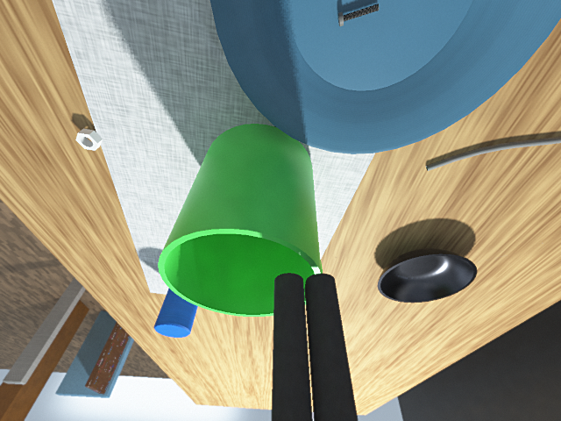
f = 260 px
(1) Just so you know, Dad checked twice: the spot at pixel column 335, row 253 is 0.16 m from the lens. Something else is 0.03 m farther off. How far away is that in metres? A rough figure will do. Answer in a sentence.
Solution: That comes to 0.19 m.
